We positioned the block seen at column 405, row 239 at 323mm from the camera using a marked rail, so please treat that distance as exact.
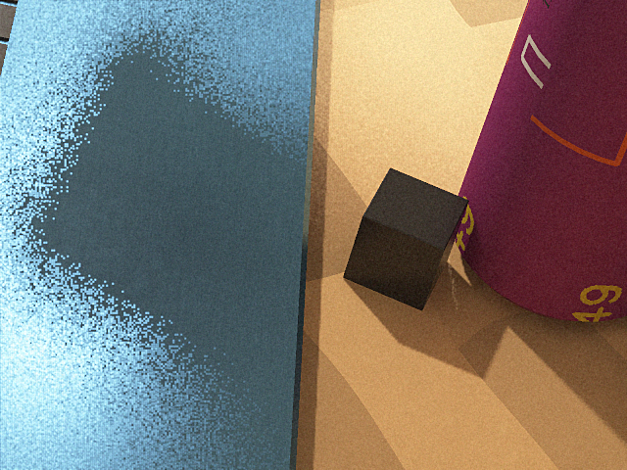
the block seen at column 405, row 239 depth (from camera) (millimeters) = 323
